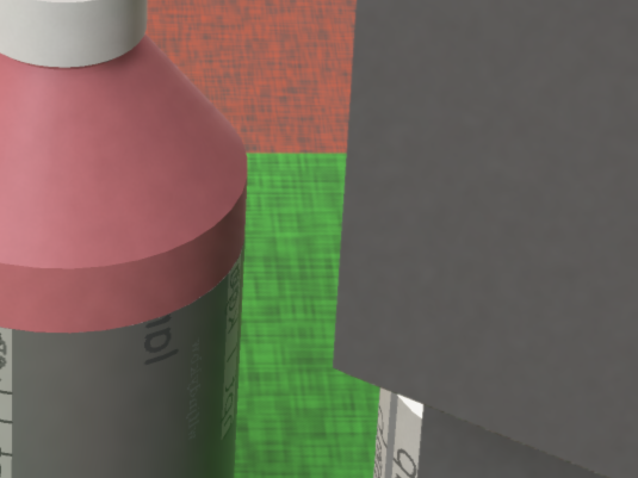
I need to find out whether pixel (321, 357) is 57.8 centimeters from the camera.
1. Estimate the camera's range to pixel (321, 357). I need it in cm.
Approx. 78.6 centimeters
